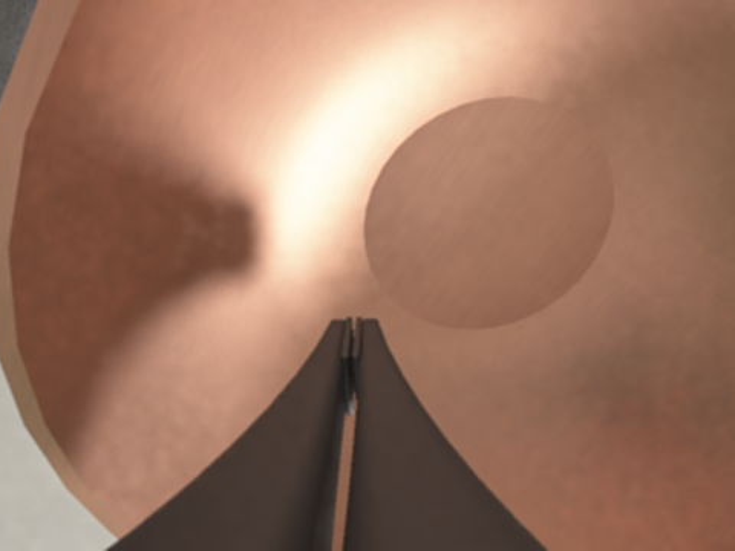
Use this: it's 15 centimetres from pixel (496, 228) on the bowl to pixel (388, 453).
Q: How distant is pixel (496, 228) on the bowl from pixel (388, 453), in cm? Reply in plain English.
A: I get 15 cm.
